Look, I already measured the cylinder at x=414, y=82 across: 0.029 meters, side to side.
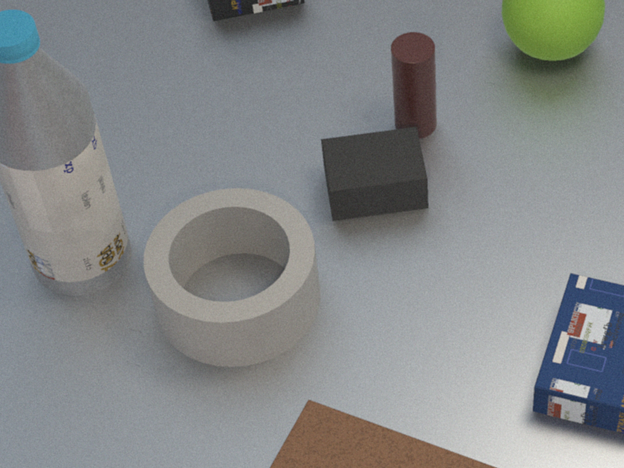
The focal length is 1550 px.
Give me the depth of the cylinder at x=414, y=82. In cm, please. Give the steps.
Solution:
Actual size = 2.9 cm (from the question)
Endpoints: (392, 85), (435, 84)
Size in the image = sqrt((435 - 392)^2 + (85 - 84)^2) = 43 px
Distance from the camera = focal length * actual size / size in the image = 1550 * 2.9 / 43 = 104.5 cm
